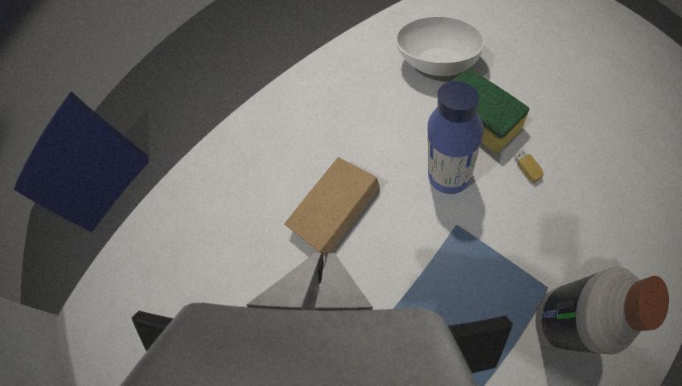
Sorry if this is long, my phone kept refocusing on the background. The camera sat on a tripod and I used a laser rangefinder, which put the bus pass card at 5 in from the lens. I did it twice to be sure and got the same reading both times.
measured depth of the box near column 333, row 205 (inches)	10.4
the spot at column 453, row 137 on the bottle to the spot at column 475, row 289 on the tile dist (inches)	5.1
